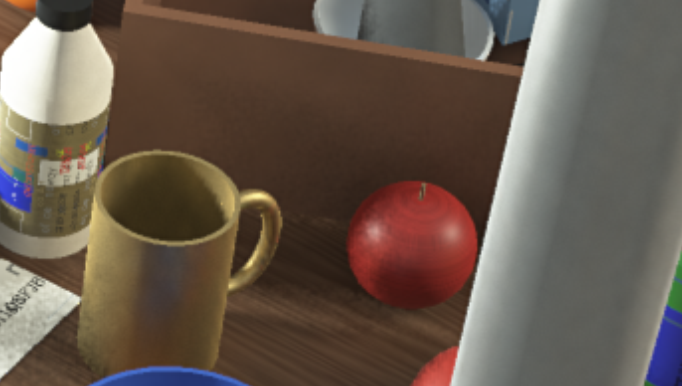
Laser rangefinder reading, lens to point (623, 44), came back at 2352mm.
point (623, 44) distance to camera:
2352mm
